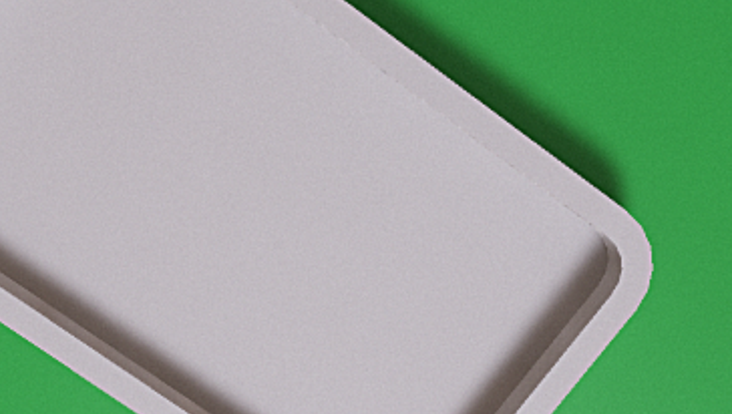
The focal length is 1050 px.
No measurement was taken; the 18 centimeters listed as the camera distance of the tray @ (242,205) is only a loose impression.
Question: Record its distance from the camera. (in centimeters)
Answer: About 24.6 centimeters.

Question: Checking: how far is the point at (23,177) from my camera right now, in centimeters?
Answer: About 23.9 centimeters.

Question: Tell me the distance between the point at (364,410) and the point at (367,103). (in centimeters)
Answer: About 7.5 centimeters.

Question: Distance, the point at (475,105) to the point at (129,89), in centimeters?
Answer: About 7.9 centimeters.

